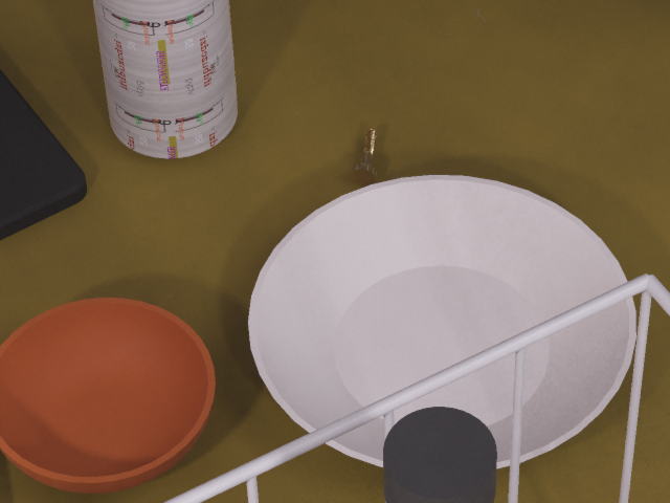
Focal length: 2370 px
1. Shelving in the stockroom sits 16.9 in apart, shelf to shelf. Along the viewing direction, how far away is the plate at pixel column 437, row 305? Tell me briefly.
The depth is 41 in.
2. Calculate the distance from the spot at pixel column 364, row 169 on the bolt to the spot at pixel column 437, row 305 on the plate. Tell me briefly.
That's roughly 3.2 in.
